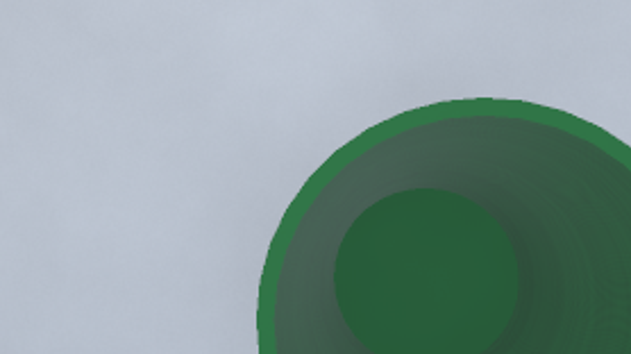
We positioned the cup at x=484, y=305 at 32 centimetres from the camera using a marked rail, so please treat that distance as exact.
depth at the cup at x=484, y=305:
32 centimetres
